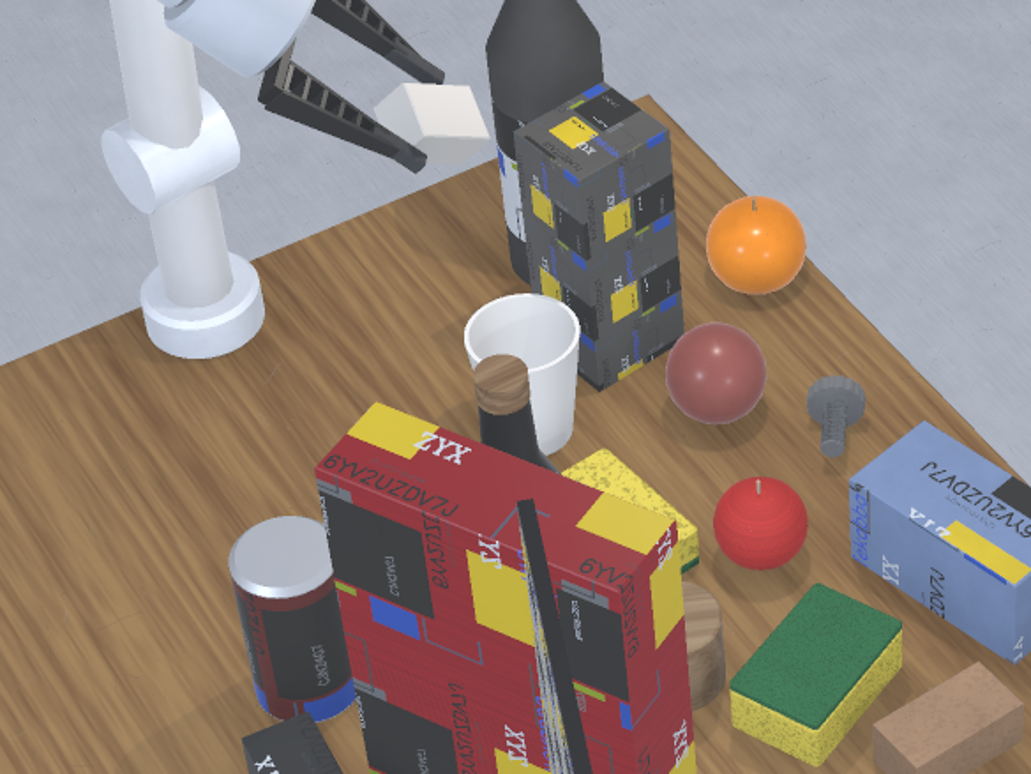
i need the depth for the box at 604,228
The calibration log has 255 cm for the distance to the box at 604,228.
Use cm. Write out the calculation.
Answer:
Distance from the camera = 255.0 cm (as stated)
There's nothing to calculate: the depth is 255.0 cm.
